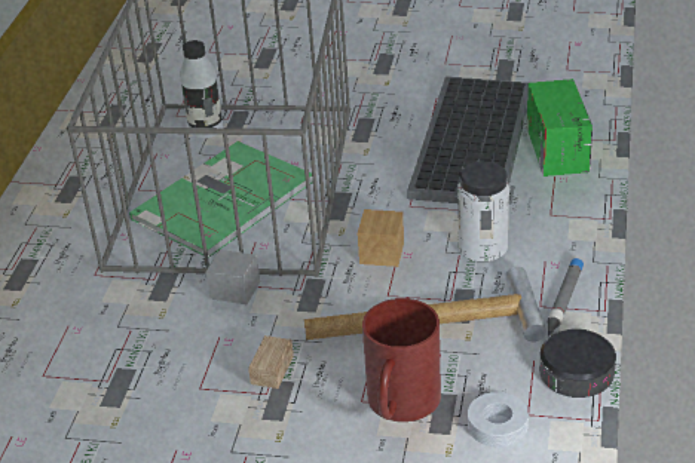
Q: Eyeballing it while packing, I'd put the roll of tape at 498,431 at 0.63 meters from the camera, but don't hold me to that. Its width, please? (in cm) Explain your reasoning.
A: Distance from the camera ≈ 145.2 cm
Edges: (468, 419), (527, 419)
Apparent size = 527 − 468 = 59 px
Focal length ≈ 1350 px
Real size = distance from the camera × apparent size ÷ focal length = 145.2 × 59 ÷ 1350 = 6.3 cm
